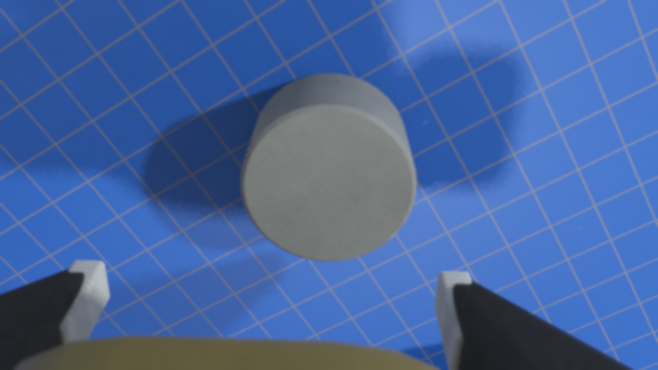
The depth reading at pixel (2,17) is 14 cm.
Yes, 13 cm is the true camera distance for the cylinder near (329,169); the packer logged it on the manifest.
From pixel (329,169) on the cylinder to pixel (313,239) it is 2 cm.
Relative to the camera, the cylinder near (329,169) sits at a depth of 13 cm.
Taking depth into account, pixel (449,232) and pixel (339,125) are 6 cm apart.
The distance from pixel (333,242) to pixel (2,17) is 9 cm.
